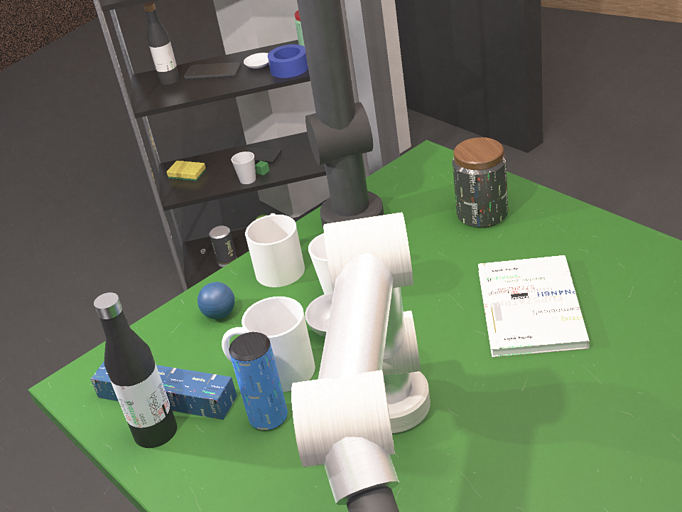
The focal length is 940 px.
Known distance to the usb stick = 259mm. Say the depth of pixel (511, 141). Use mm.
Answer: Pixel (511, 141) has a depth from the camera of 3351mm.
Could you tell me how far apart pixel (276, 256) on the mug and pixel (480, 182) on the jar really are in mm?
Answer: The segment joining pixel (276, 256) on the mug and pixel (480, 182) on the jar has a length of 339mm.
